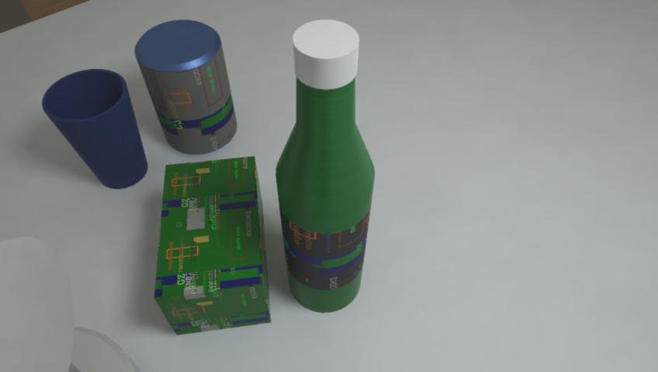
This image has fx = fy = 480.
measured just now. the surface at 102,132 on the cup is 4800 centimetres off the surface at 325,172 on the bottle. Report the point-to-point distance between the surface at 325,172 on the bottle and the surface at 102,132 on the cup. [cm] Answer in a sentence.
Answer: That 4800 centimetres doesn't fit this picture. I'd estimate 22.8 centimetres.
